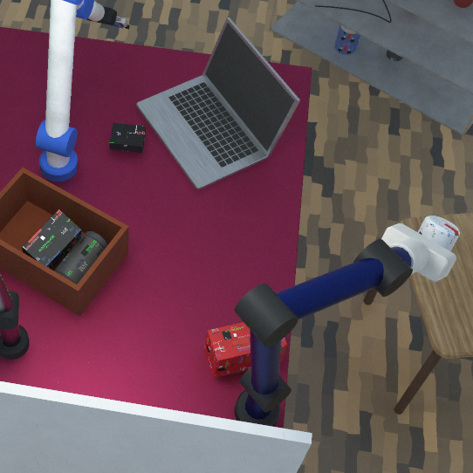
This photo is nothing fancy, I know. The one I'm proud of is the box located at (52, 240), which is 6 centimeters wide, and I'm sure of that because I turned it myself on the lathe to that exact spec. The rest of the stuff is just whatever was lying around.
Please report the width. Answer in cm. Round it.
6 centimeters.
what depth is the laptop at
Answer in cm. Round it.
179 centimeters.
